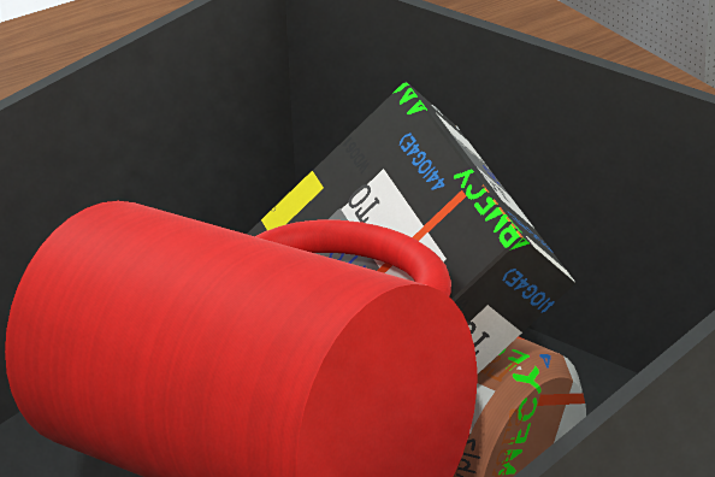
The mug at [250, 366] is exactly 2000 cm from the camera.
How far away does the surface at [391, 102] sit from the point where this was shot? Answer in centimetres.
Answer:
69 cm.
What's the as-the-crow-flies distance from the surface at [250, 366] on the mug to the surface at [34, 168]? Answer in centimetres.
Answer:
21.2 cm.
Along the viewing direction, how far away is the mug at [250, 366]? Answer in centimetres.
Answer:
It looks closer to 56 cm, so I'd double-check that 2000 cm.
